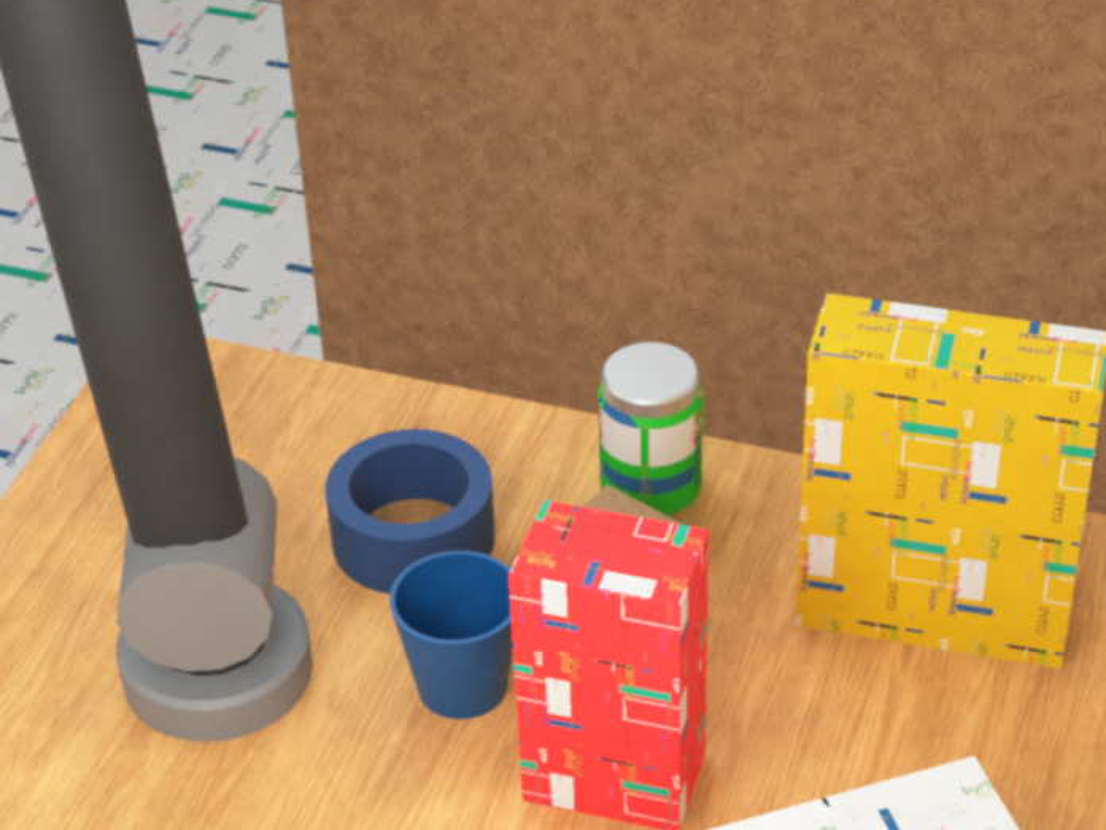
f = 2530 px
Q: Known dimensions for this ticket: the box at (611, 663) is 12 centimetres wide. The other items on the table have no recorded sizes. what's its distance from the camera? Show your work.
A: True size ~ 12.0 cm (as stated)
Opposite edges: (515, 664), (706, 667)
Size in the image = sqrt((706 - 515)**2 + (667 - 664)**2) = 191 px
Distance from the camera = focal length * true size / size in the image = 2530 * 12.0 / 191 = 159.0 cm
